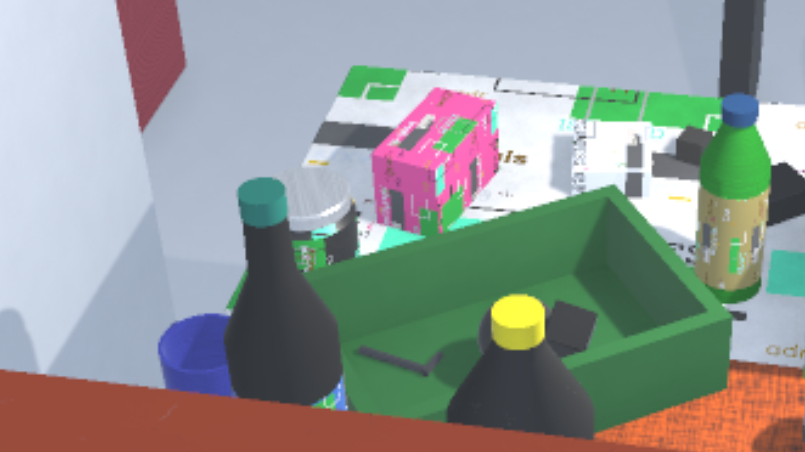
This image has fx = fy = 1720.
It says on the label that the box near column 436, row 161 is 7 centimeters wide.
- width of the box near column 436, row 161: 7 centimeters
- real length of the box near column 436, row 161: 11 centimeters
